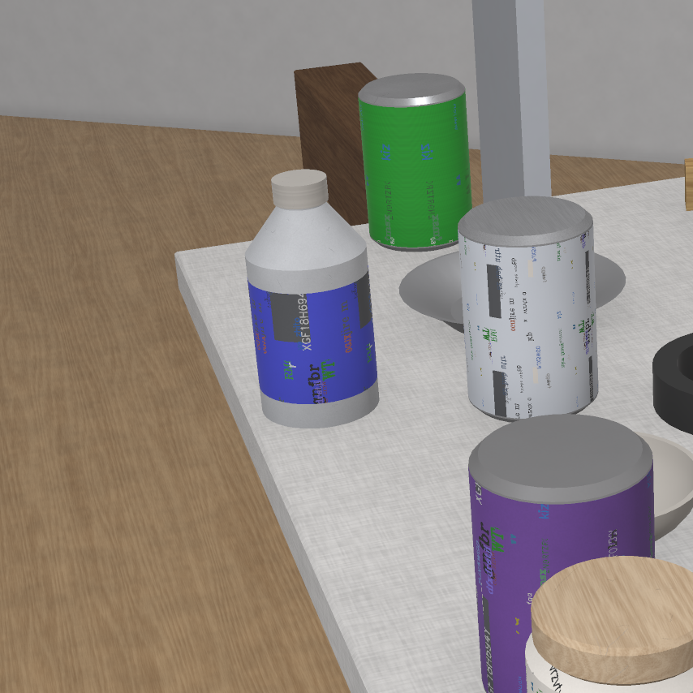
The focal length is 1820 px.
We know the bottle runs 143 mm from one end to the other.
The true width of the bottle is 66 mm.
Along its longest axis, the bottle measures 143 mm.
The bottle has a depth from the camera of 979 mm.
